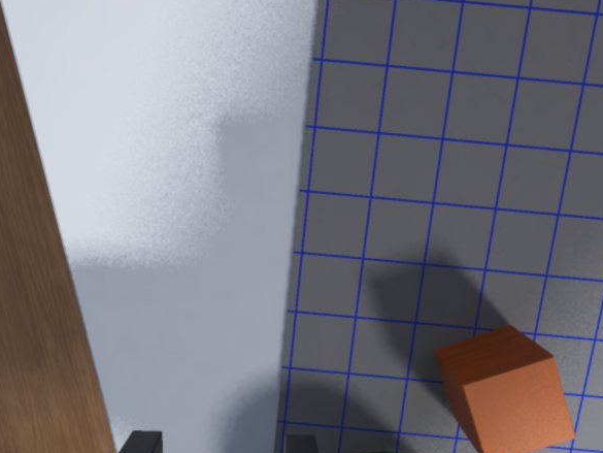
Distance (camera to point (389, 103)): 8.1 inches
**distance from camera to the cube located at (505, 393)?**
about 7.3 inches

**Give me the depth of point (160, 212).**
about 8.2 inches

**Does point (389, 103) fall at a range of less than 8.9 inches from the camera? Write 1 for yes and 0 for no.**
1

